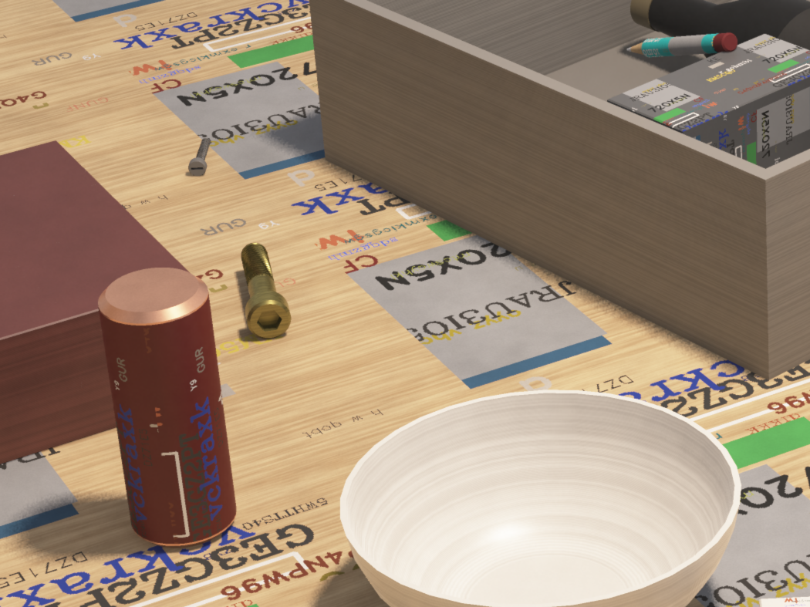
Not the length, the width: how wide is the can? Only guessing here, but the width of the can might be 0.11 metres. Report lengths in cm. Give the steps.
Distance: about 132.7 cm
Opposite edges: (115, 415), (221, 400)
Span in pixels = sqrt((221 - 115)^2 + (415 - 400)^2) = 107 px
Focal length: about 2730 px
Real span = distance * span in pixels / focal length = 132.7 * 107 / 2730 = 5.2 cm
